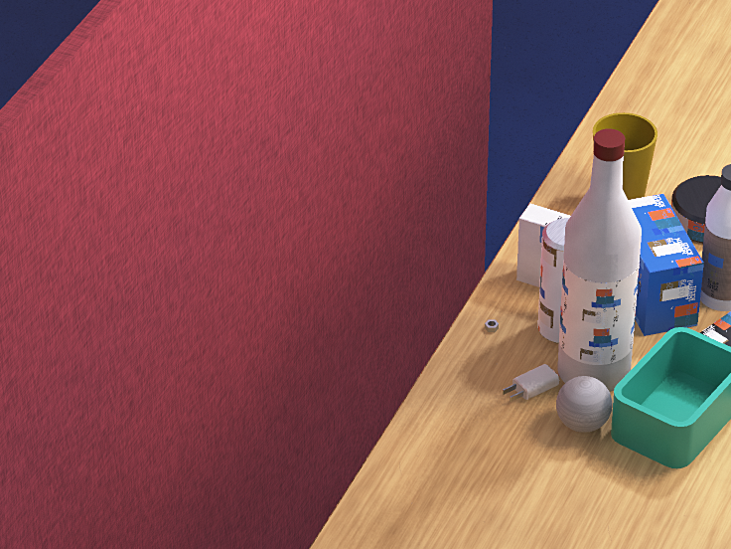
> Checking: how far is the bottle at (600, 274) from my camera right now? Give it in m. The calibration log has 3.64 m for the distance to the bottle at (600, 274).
The camera is separated from the bottle at (600, 274) by 3.64 m.
